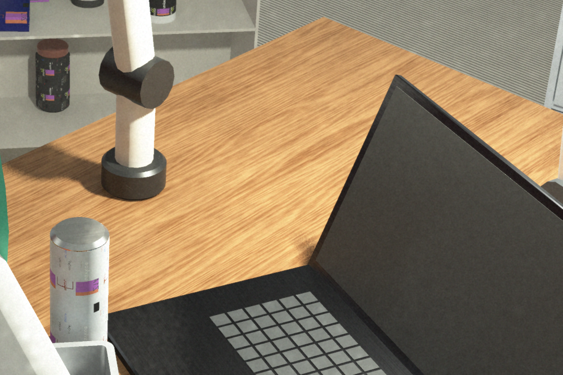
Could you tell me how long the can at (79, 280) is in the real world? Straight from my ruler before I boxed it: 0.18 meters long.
0.18 meters
